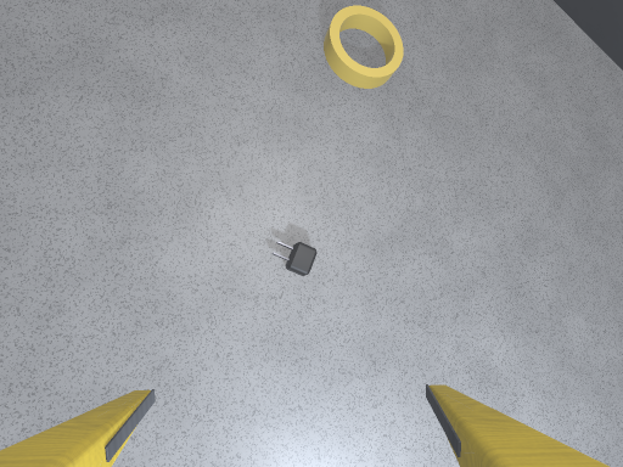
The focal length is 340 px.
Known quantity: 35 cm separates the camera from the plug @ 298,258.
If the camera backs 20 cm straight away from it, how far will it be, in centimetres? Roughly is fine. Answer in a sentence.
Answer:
That would be 55 cm.
